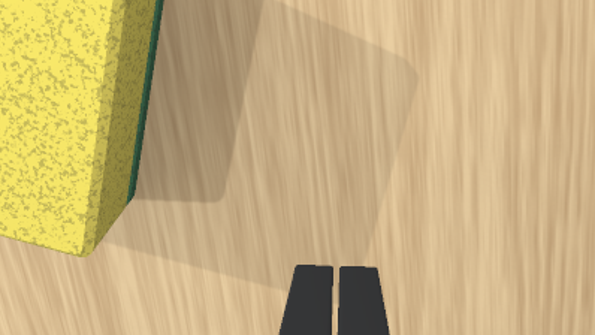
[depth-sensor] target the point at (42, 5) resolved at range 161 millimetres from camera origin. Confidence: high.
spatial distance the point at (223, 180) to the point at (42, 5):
65 millimetres
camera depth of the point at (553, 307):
207 millimetres
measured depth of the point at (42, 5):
161 millimetres
